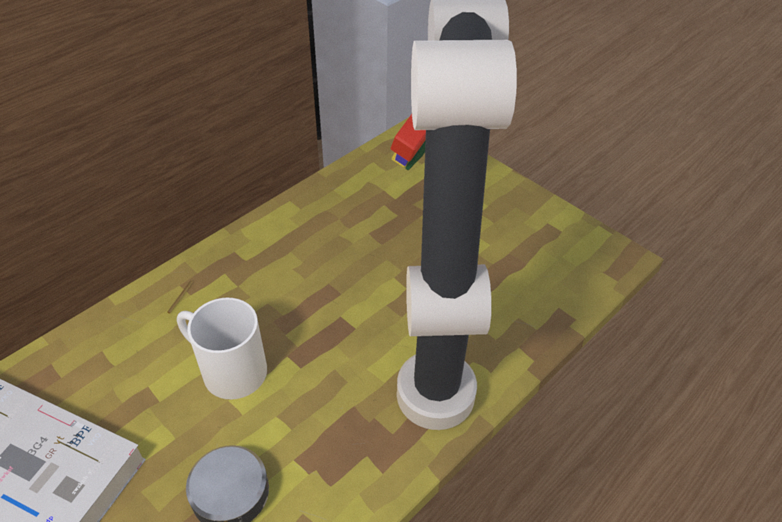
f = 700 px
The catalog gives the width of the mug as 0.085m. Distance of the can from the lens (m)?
0.822m

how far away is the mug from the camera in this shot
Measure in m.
0.971m

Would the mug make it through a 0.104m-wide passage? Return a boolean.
true

